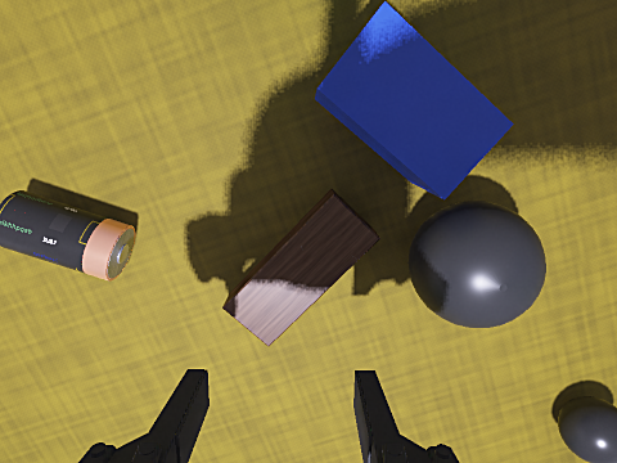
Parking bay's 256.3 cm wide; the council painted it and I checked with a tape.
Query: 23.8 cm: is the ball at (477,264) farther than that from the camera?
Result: Nope.
